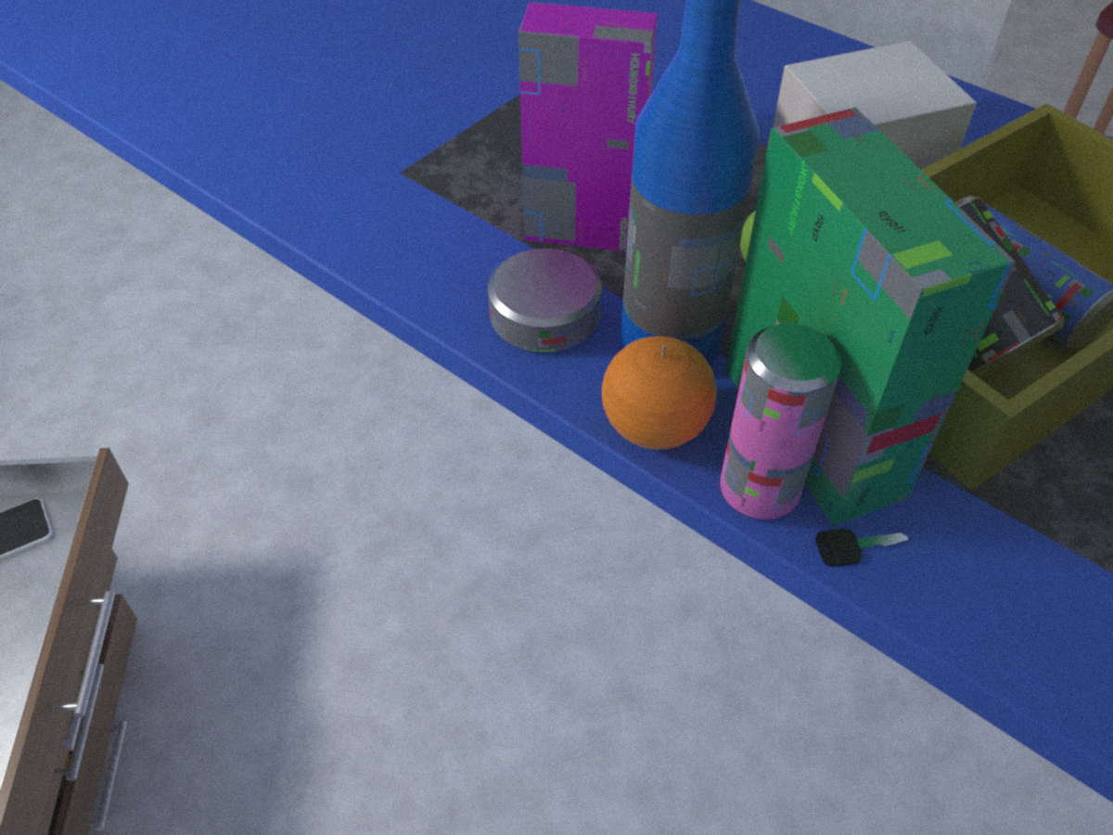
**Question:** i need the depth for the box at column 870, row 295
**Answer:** around 21 inches

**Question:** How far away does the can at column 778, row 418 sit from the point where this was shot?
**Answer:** around 23 inches

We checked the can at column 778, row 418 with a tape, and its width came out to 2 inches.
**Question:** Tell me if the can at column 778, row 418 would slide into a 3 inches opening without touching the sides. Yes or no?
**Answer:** yes

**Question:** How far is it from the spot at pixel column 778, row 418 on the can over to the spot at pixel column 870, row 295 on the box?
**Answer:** around 3 inches

